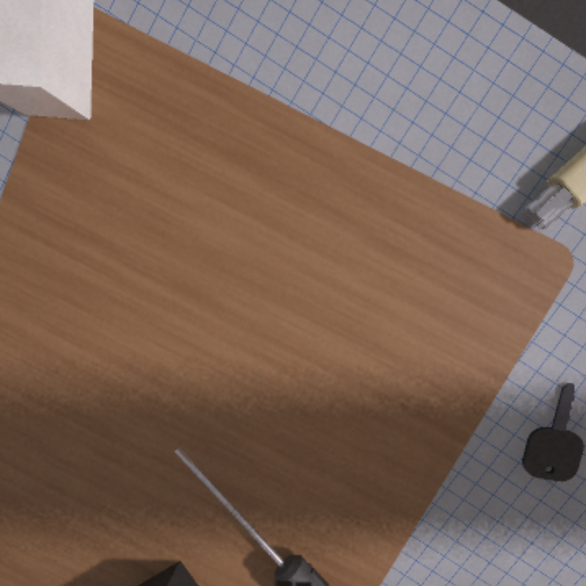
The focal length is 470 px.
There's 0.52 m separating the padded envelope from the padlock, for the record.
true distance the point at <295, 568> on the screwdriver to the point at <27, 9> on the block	0.258 m
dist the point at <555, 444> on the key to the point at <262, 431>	0.139 m
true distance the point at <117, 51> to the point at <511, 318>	0.215 m
